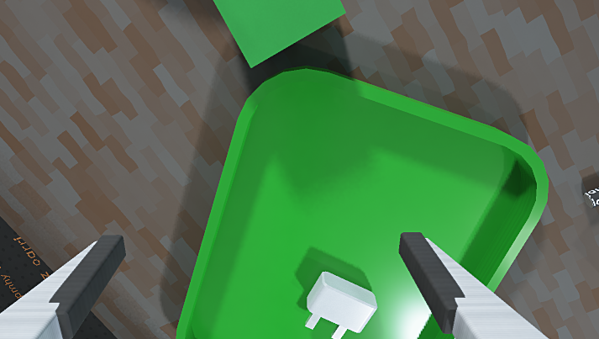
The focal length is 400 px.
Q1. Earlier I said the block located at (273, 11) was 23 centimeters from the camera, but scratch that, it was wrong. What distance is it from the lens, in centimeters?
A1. 19.2 centimeters, roughly.

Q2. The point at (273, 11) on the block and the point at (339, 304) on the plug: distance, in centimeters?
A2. Around 19.5 centimeters.

